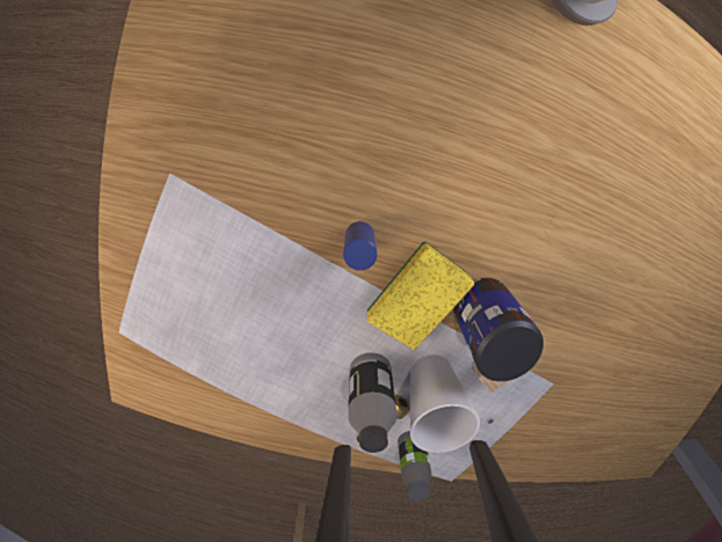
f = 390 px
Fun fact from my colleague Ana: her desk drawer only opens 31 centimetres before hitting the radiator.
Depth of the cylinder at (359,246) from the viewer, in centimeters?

36.2 centimetres

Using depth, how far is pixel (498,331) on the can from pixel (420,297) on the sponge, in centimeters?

10.4 centimetres

